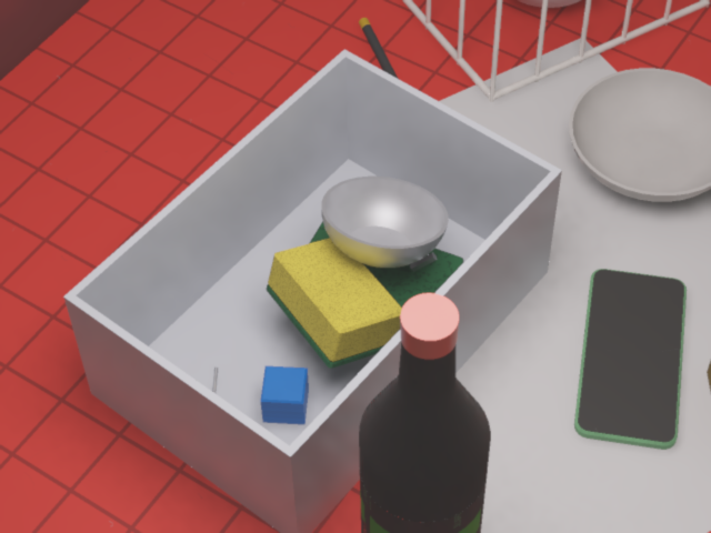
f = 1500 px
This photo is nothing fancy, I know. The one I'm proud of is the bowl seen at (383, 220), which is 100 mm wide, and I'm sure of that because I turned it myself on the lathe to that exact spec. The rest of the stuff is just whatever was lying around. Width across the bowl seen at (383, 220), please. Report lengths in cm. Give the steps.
True size = 10.0 cm (your figure)
So the width is 10.0 cm.
